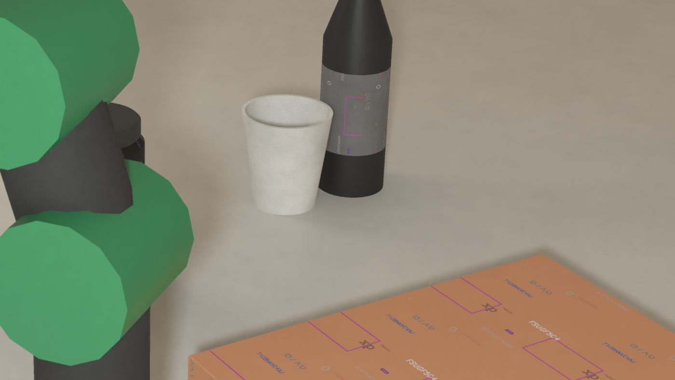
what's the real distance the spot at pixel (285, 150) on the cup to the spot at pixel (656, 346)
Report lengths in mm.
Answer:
397 mm
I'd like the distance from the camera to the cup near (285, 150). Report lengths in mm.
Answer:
1496 mm
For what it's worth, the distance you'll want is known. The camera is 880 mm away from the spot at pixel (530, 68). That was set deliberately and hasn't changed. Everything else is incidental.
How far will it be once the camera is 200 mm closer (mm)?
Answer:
680 mm
